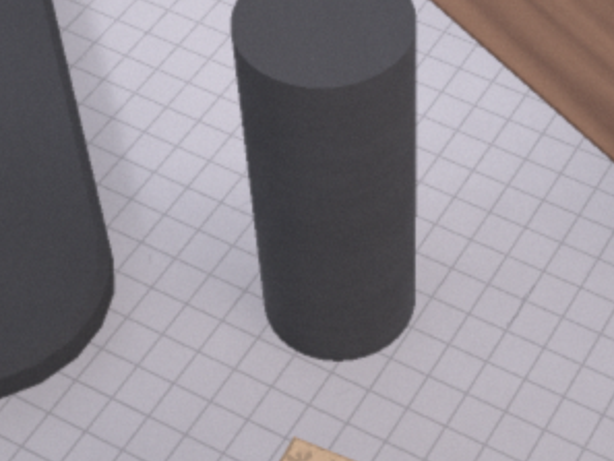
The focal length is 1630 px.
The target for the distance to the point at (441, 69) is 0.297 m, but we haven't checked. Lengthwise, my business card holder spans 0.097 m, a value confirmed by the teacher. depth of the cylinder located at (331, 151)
approx. 0.26 m
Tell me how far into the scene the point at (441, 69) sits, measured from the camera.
approx. 0.352 m
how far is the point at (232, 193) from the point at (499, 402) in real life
approx. 0.072 m
